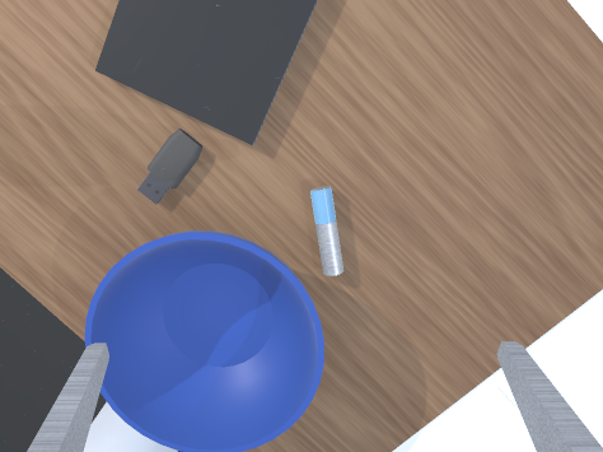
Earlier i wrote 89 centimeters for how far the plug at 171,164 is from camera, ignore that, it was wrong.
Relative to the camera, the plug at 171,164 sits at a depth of 24 centimeters.
